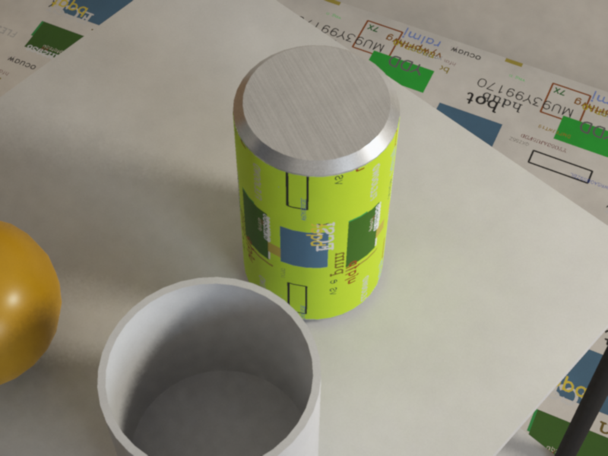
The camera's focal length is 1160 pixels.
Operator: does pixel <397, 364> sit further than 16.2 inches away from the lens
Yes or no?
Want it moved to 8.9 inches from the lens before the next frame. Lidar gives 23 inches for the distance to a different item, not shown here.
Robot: yes
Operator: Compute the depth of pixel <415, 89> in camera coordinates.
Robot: Its depth is about 50.2 inches.
